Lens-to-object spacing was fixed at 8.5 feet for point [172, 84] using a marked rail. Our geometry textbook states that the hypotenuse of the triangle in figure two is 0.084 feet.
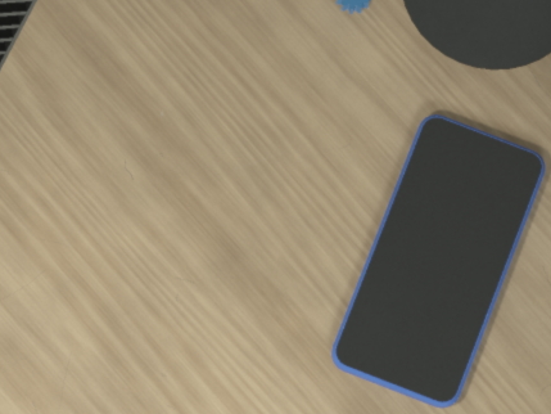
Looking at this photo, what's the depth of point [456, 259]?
8.4 feet
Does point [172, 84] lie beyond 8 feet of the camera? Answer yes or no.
Yes
